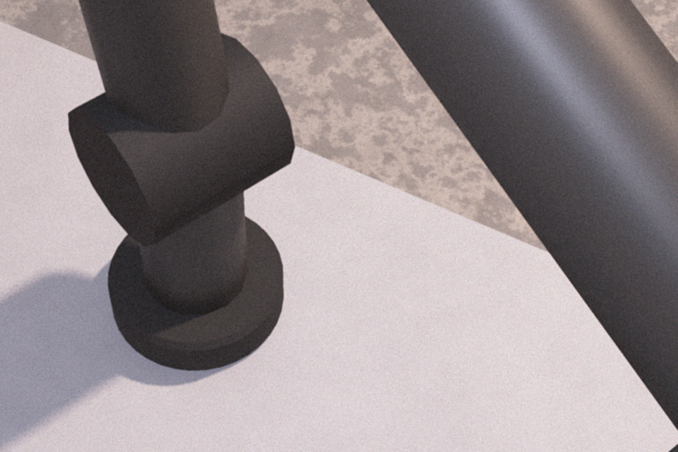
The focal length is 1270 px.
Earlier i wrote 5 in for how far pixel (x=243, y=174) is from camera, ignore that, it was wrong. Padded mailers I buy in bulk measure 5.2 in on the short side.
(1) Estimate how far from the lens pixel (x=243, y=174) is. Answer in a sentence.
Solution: Pixel (x=243, y=174) sits about 29 in away.
